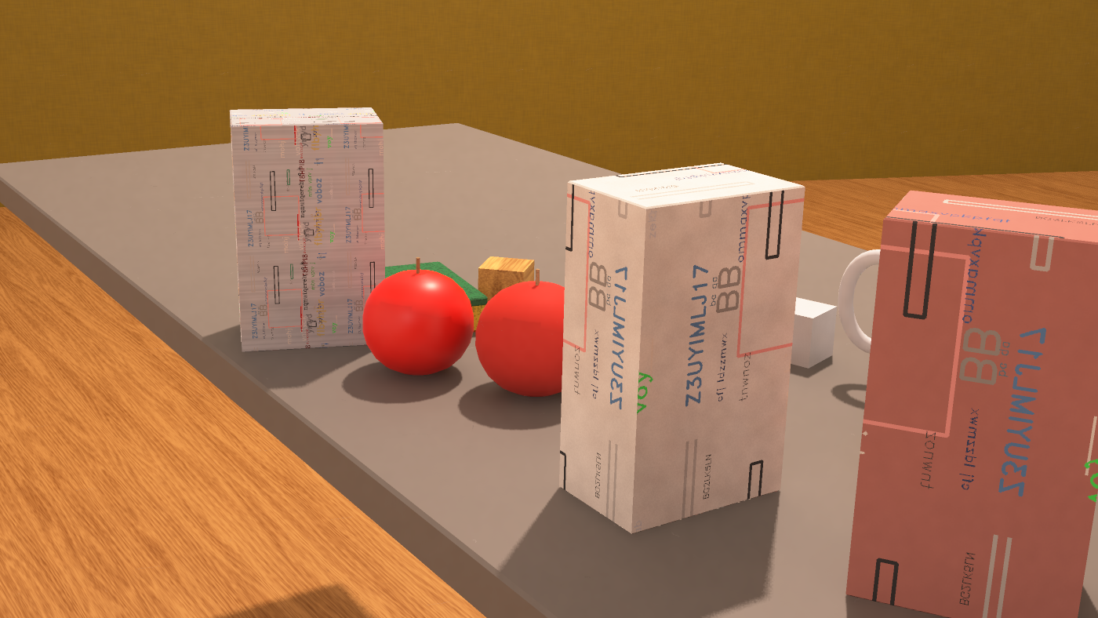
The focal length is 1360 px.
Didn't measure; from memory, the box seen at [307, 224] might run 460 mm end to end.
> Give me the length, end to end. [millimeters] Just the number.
163
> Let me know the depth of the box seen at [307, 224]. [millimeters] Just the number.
907
